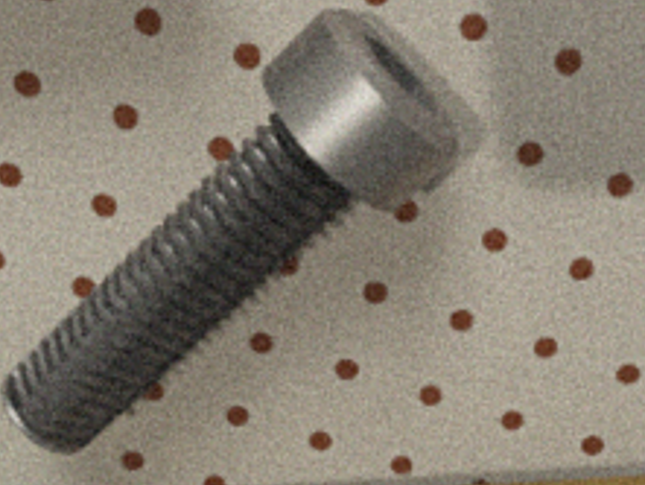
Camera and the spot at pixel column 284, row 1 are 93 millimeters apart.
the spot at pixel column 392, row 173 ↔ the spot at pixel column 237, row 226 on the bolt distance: 14 millimeters
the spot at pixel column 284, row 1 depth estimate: 93 millimeters
